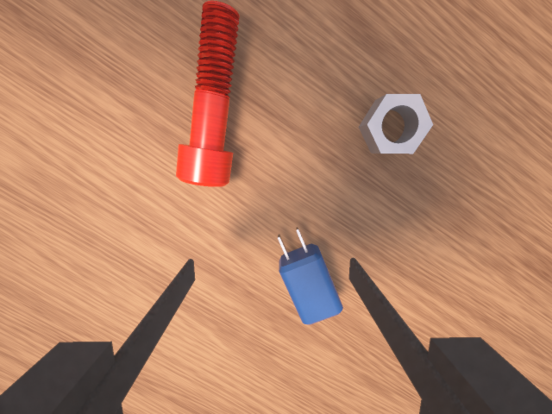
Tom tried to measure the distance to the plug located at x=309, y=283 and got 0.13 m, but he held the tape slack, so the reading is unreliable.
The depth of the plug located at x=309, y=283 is 0.158 m.
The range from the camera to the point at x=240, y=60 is 0.154 m.
